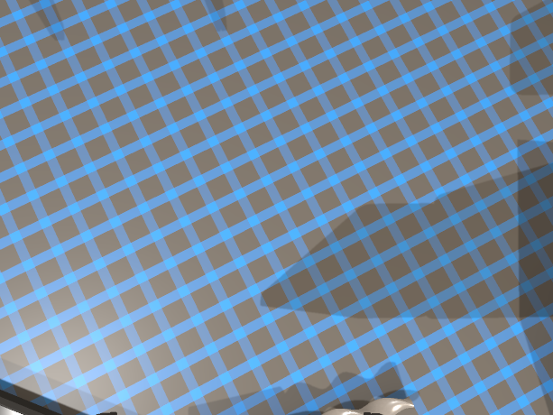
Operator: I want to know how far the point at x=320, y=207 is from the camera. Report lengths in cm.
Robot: 18.1 cm
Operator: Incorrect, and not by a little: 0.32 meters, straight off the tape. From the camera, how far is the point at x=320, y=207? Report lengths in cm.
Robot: 32 cm
